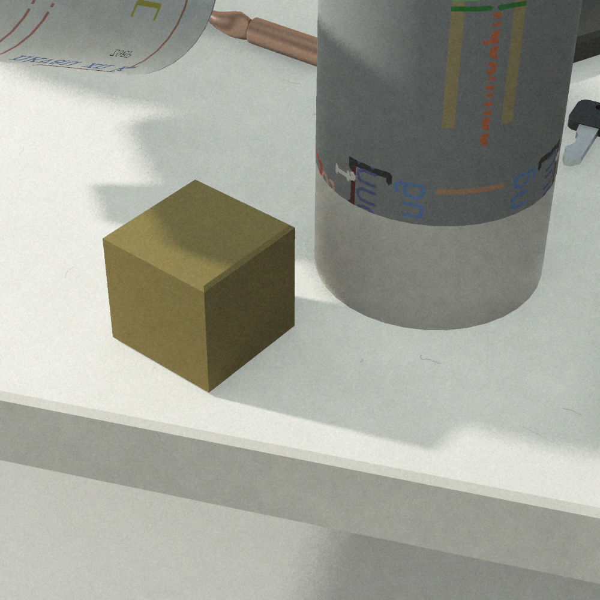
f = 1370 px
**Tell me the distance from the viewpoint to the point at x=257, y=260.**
about 0.394 meters

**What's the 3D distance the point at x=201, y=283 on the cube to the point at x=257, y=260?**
about 0.021 meters

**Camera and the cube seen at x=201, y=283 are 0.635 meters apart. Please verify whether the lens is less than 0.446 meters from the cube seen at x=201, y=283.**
no

